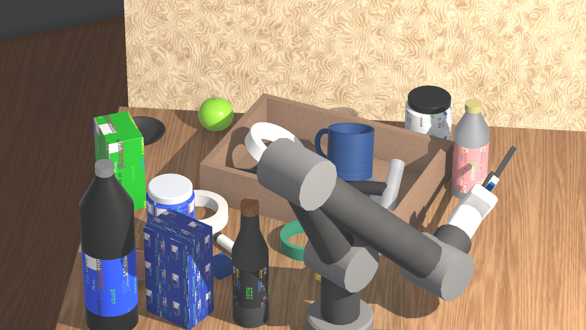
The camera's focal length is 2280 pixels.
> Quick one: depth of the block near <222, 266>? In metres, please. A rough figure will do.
3.9 m.
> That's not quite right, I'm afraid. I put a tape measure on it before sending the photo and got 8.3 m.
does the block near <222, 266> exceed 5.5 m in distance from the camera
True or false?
True.
